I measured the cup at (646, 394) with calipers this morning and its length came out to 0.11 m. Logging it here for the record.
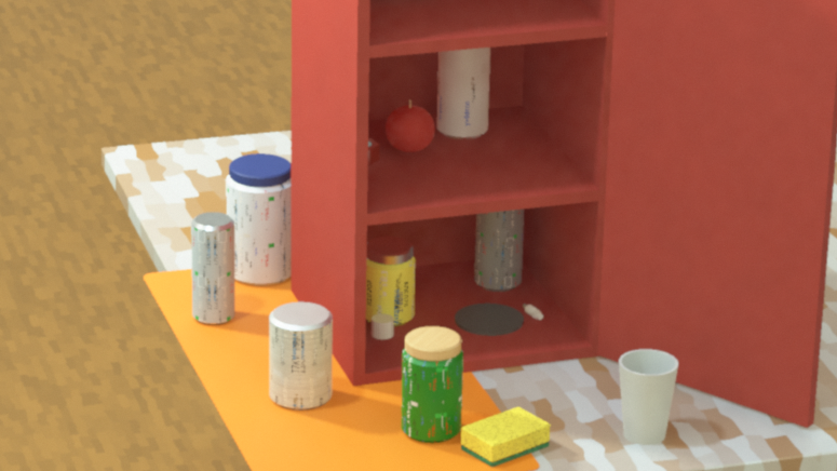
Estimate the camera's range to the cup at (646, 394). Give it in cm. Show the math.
Physical span = 11.0 cm (as stated)
Edges: (648, 350), (648, 444)
Span in the image = 444 − 350 = 94 px
Focal length ≈ 3160 px
Depth = focal length × physical span ÷ span in the image = 3160 × 11.0 ÷ 94 = 369.8 cm
